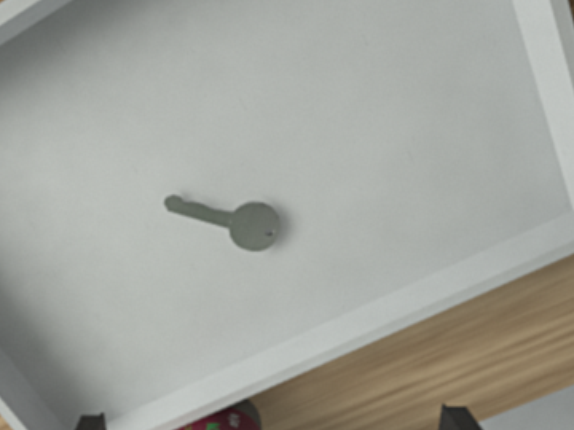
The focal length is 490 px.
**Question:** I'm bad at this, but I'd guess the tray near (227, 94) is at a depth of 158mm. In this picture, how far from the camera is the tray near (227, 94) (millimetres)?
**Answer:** Roughly 219mm.

